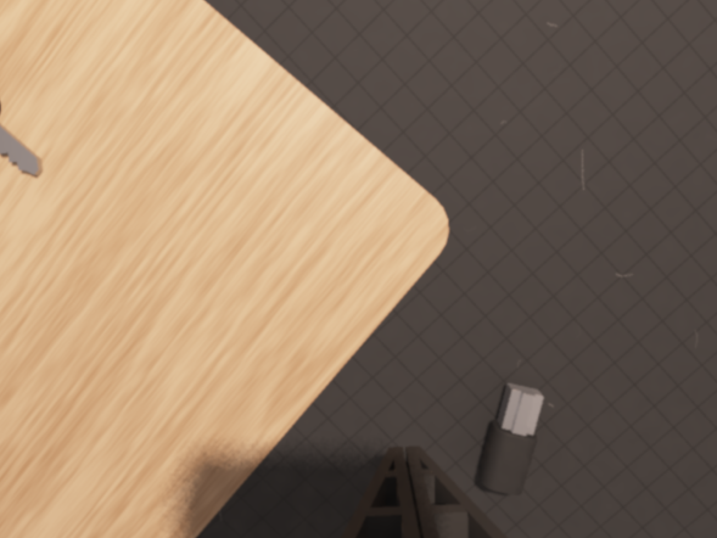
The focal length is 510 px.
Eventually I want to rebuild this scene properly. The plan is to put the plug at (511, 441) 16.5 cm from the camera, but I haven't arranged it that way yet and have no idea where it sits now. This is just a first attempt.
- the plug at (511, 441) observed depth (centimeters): 18
